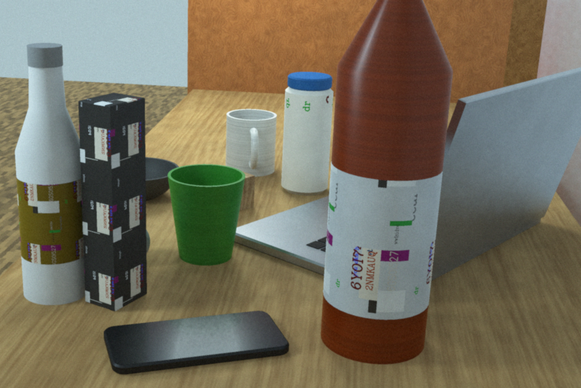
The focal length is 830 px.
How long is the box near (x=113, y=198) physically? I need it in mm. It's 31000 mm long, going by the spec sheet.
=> 31000 mm can't be right. It looks like about 194 mm.
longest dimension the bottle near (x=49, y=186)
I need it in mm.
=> Around 235 mm long.
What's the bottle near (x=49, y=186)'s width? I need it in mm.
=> 55 mm, roughly.
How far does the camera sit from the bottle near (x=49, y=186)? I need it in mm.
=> About 726 mm from the camera.
